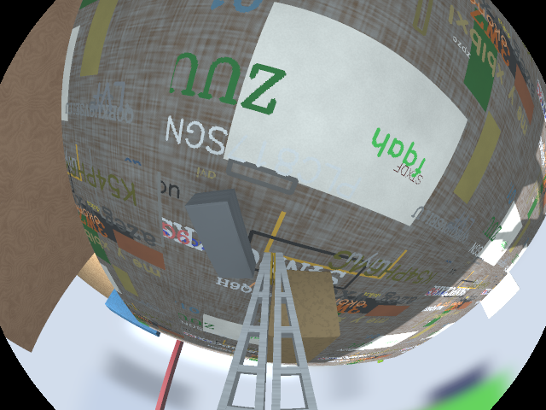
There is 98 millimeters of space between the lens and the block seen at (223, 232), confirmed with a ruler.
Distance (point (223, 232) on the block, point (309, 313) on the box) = 73 millimeters.
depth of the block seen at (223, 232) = 98 millimeters.
